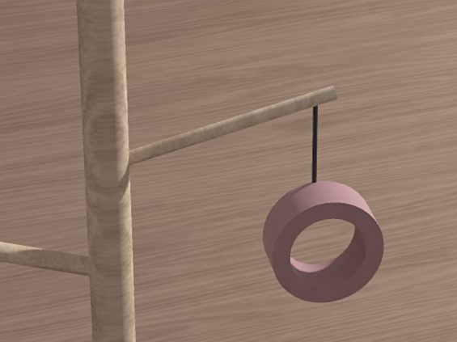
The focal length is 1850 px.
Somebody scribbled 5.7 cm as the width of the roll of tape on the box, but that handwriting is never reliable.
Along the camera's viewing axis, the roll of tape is 77 cm out.
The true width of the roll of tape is 4.6 cm.
